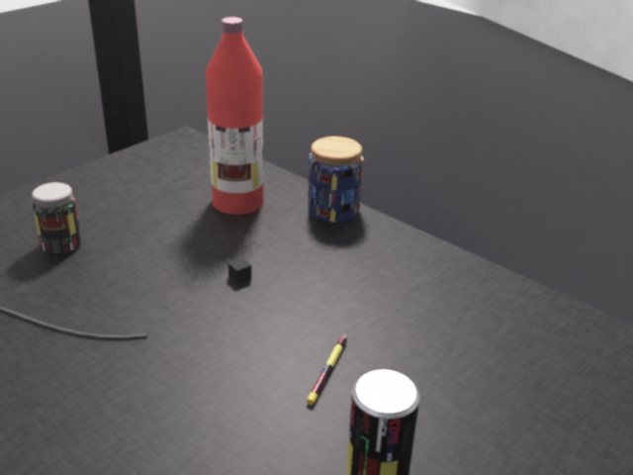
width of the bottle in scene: 3.4 inches
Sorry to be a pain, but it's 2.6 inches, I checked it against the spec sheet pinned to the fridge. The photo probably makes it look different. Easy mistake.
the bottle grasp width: 2.6 inches
